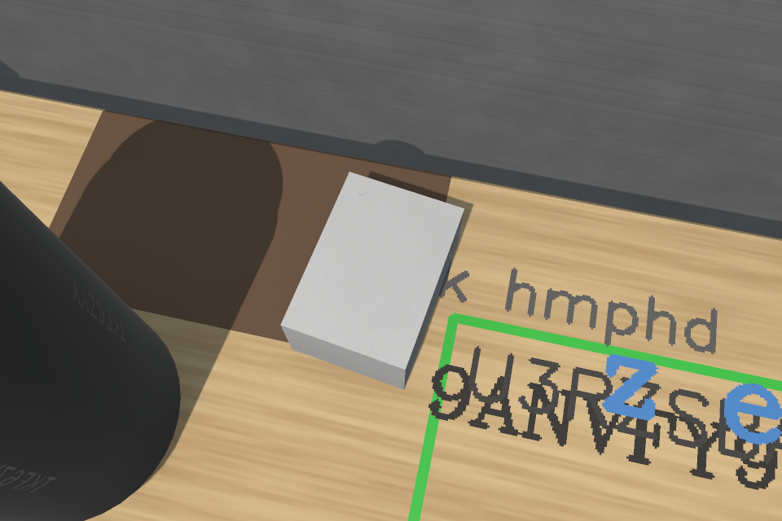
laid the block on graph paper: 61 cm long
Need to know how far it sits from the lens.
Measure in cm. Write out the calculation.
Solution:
61 cm can't be right, so I'll go by the picture.
True size ≈ 6.1 cm
Endpoints: (339, 365), (403, 188)
Apparent size = sqrt((403 - 339)^2 + (365 - 188)^2) = 188 px
Focal length ≈ 710 px
Depth = focal length * true size / apparent size = 710 * 6.1 / 188 = 23.0 cm
